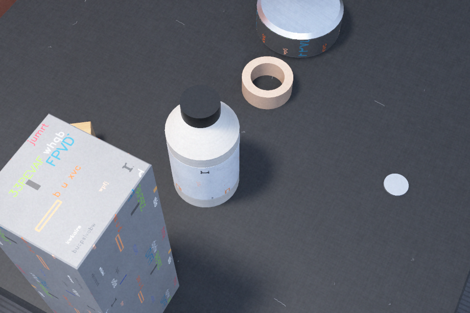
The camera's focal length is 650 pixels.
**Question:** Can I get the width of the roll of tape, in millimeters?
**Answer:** Something like 47 millimetres.

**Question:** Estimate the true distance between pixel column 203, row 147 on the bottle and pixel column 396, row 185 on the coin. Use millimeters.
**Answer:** Straight line: 187 millimetres.

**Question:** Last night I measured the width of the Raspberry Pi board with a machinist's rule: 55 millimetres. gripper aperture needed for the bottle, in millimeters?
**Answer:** 56 millimetres

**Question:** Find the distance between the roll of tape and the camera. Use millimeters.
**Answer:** Roughly 625 millimetres from the viewpoint.

